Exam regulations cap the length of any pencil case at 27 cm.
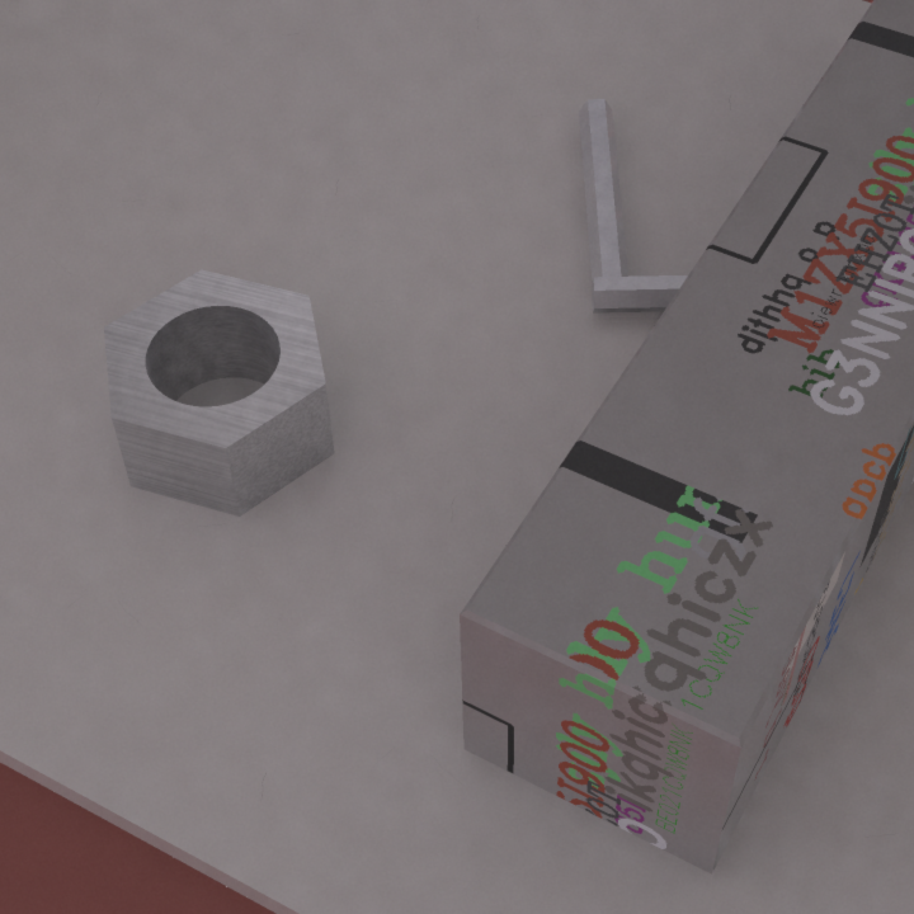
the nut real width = 4 cm
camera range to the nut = 32 cm
